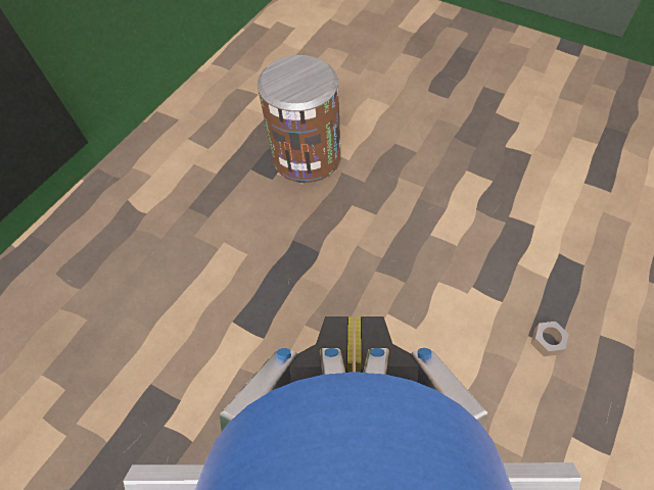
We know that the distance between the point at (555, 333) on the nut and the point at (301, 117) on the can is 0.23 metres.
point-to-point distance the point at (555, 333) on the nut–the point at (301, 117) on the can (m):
0.23
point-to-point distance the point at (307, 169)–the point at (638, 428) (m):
0.291
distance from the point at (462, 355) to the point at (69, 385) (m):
0.259
